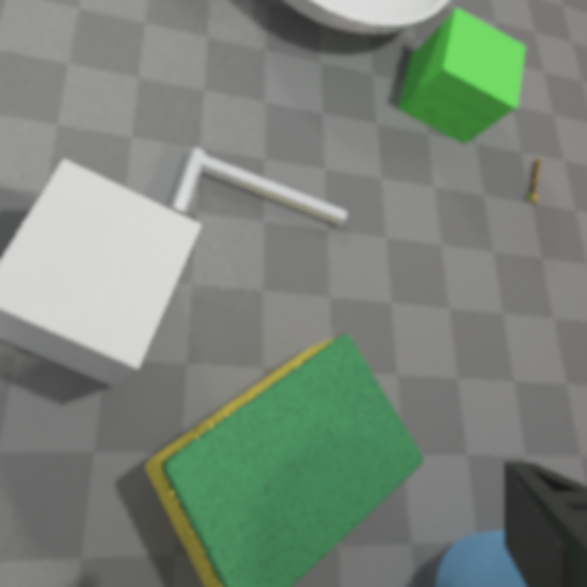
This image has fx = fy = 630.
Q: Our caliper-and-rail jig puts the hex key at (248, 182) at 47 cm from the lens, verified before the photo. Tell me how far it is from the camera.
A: 47 cm
